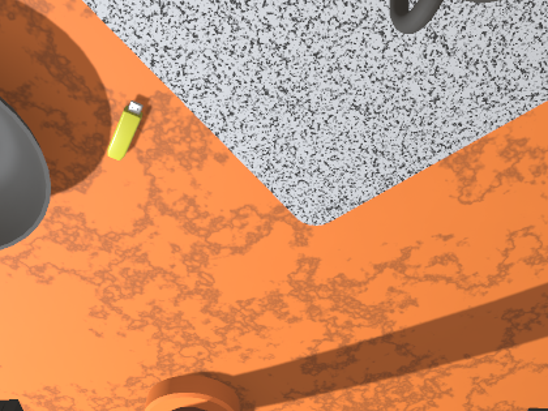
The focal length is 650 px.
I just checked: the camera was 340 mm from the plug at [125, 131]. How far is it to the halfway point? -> 170 mm.
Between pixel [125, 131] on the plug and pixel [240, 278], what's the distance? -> Roughly 125 mm.
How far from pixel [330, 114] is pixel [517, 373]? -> Roughly 265 mm.
